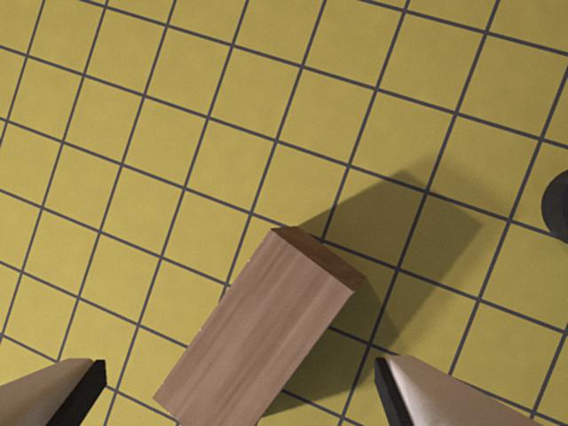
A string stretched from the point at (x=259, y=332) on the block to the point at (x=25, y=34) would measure 0.211 metres.
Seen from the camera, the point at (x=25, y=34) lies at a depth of 0.291 metres.
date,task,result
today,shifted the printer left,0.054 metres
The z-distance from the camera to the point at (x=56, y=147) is 0.286 metres.
